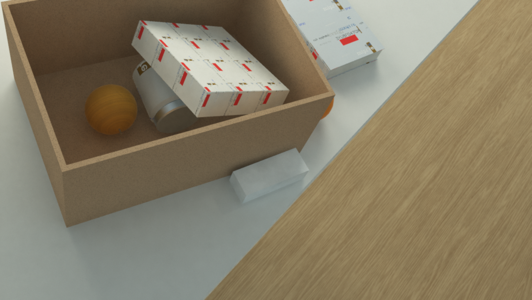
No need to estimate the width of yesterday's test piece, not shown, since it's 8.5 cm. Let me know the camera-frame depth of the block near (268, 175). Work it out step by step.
Real span ~ 4.9 cm
Edges: (263, 160), (275, 189)
Span in the image = sqrt((275 - 263)**2 + (189 - 160)**2) = 31 px
Focal length ~ 600 px
Distance = focal length * real span / span in the image = 600 * 4.9 / 31 = 94.8 cm
